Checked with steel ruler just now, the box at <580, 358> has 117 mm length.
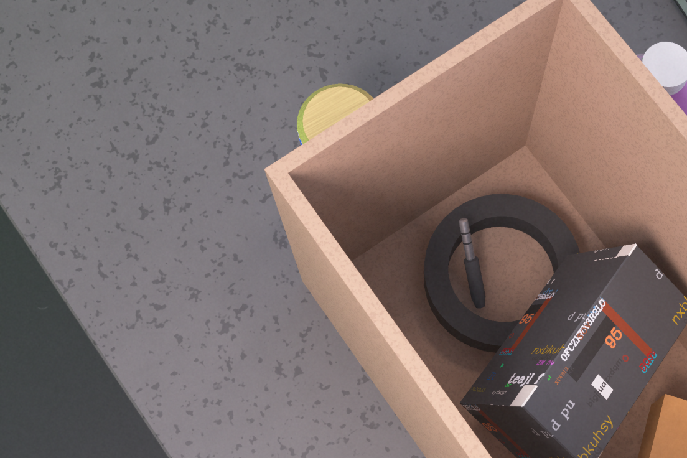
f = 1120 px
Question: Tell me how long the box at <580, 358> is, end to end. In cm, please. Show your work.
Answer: Real size = 11.7 cm (as stated)
No estimate is needed, so the answer is 11.7 cm.
